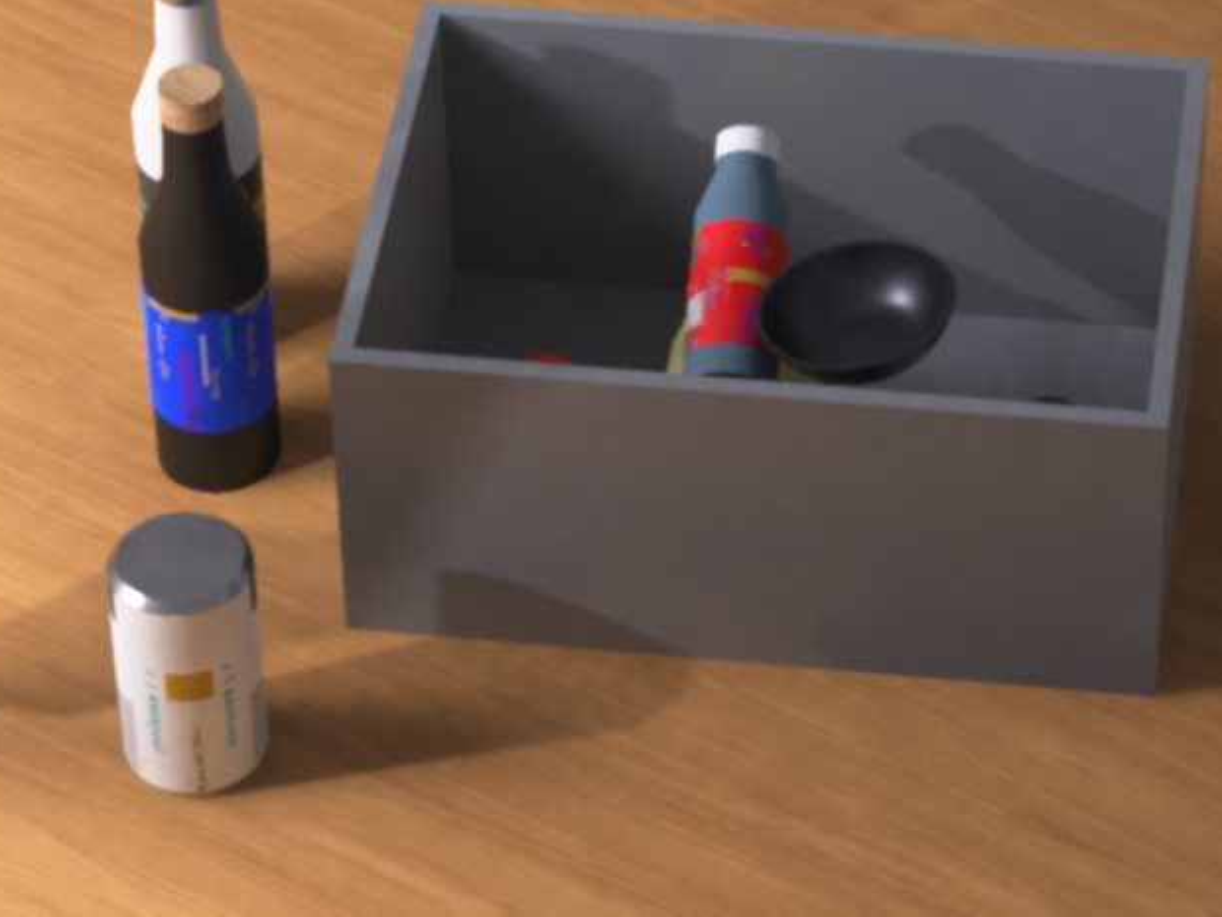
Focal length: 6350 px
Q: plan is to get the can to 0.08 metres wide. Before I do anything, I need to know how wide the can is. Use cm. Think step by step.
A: Distance from the camera ≈ 284.8 cm
Endpoints: (115, 660), (260, 645)
Span in the image = sqrt((260 - 115)^2 + (660 - 645)^2) = 146 px
True span = distance from the camera * span in the image / focal length = 284.8 * 146 / 6350 = 6.5 cm
